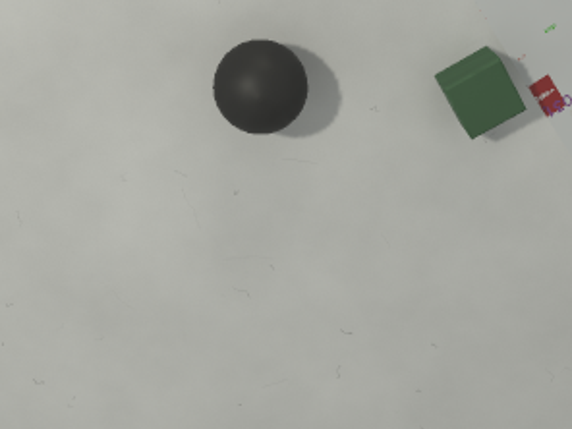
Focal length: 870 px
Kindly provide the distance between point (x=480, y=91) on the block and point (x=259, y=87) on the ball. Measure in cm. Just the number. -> 9.2
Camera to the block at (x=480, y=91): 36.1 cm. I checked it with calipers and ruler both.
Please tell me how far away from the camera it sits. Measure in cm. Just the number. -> 36.1
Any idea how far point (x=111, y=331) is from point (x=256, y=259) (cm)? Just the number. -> 8.1
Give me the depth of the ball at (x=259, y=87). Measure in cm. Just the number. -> 34.5
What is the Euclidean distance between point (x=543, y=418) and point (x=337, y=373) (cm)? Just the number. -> 11
